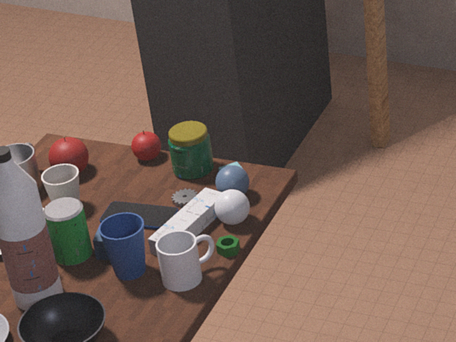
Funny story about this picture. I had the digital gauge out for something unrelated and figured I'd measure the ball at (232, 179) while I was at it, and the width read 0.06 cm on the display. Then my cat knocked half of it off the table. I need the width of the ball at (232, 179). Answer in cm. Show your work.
0.06 cm can't be right, so I'll go by the picture.
Distance from the camera: about 223.5 cm
Edges: (216, 178), (249, 180)
Size in pixels = sqrt((249 - 216)^2 + (180 - 178)^2) = 33 px
Focal length: about 1150 px
Actual size = distance from the camera * size in pixels / focal length = 223.5 * 33 / 1150 = 6.4 cm
